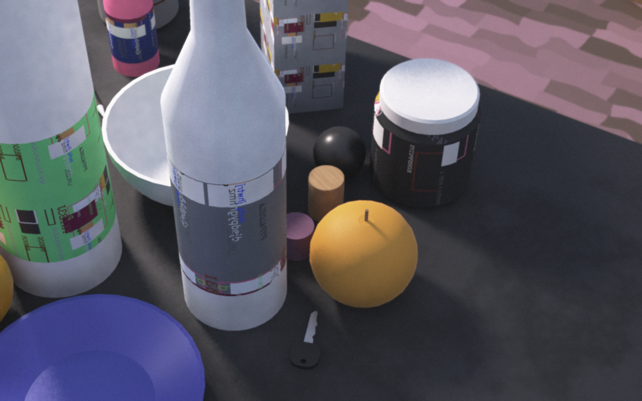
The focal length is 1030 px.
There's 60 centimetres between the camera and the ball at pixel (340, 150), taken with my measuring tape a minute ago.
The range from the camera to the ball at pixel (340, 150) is 60 centimetres.
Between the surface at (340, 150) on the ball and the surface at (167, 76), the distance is 12 centimetres.
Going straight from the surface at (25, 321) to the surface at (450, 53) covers 127 centimetres.
